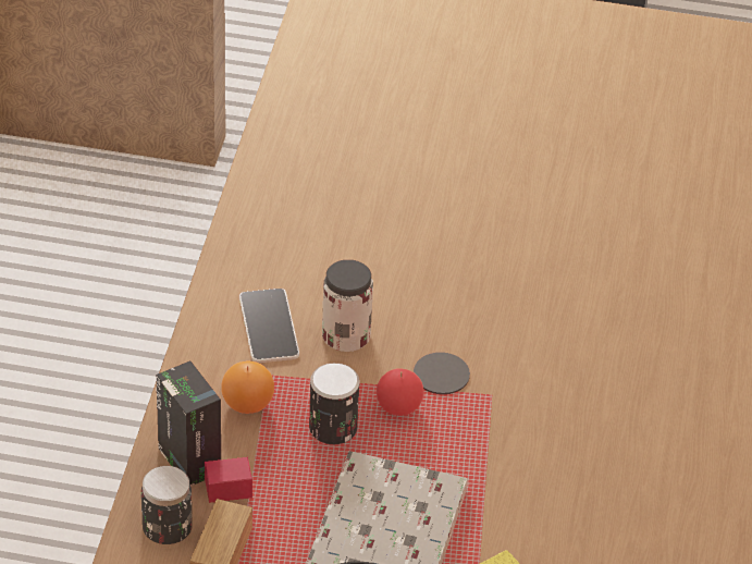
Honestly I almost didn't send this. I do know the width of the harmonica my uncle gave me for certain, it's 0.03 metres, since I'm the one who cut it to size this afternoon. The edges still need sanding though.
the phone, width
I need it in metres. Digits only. 0.08
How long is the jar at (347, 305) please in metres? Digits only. 0.15
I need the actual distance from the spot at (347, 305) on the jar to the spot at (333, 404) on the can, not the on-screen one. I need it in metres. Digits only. 0.2
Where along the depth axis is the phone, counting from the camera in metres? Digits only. 4.08
